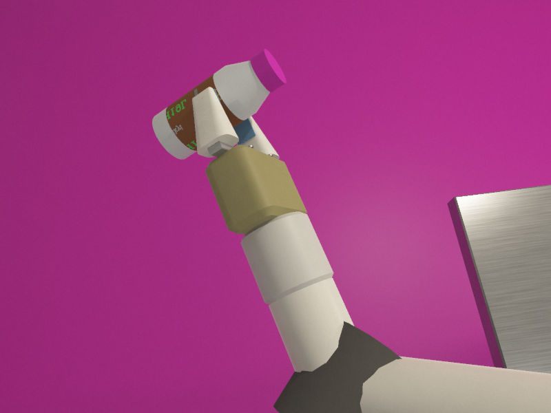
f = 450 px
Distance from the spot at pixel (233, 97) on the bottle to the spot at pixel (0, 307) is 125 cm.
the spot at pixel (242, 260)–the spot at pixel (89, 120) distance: 70.4 cm
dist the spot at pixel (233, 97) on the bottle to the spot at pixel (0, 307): 125 cm
